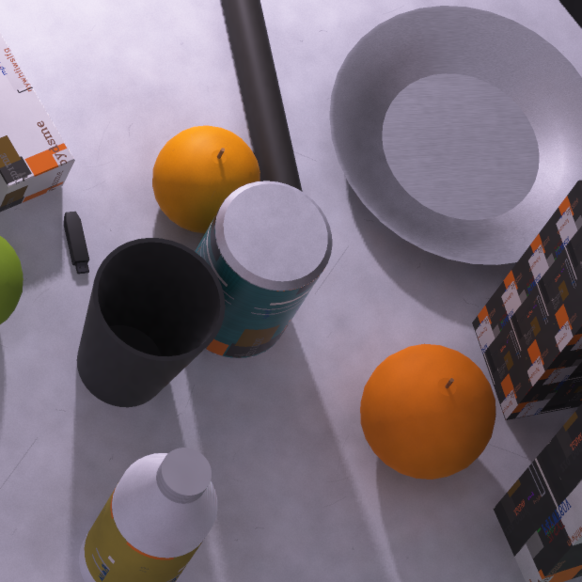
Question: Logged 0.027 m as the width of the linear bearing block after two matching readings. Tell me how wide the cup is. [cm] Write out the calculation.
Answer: Distance from the camera ≈ 237.2 cm
Edge pixels: (88, 310), (212, 339)
Size in pixels = √((212 − 88)² + (339 − 310)²) = 127 px
Focal length ≈ 3930 px
Physical size = distance from the camera × size in pixels / focal length = 237.2 × 127 / 3930 = 7.7 cm
